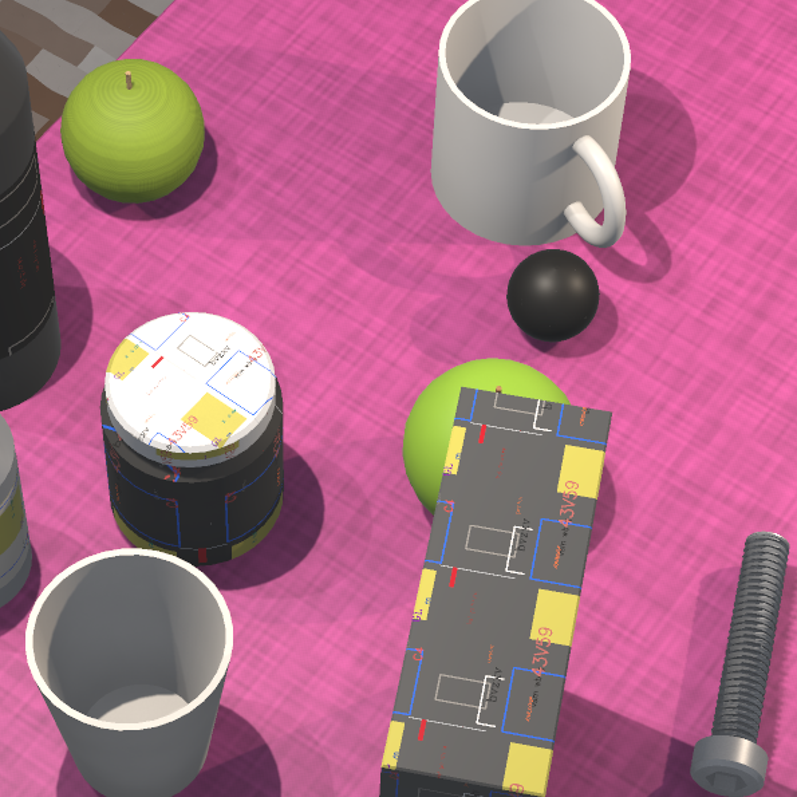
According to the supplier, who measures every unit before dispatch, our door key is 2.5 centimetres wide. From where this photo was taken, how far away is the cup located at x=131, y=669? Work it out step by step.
Physical span ≈ 8.0 cm
Endpoints: (53, 714), (232, 624)
Span in the image = √((232 − 53)² + (714 − 624)²) = 200 px
Focal length ≈ 2750 px
Distance = focal length × physical span / span in the image = 2750 × 8.0 / 200 = 110.0 cm
